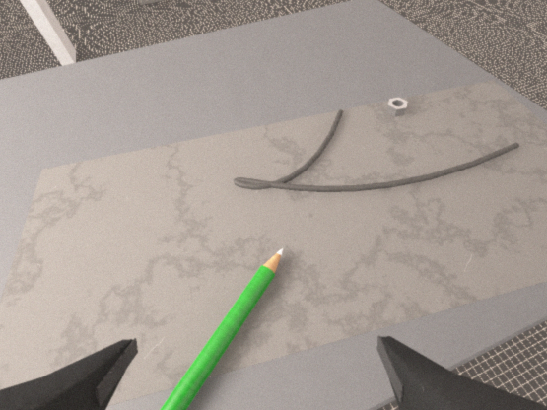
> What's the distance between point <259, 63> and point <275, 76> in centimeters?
~4 cm.
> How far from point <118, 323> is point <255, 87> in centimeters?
~29.4 cm.
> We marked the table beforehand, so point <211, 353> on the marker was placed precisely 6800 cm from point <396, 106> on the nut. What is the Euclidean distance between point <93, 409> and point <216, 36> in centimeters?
~50.1 cm.
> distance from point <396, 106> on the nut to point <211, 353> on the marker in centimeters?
Roughly 29.1 cm. The 6800 cm figure must have the wrong number or unit.
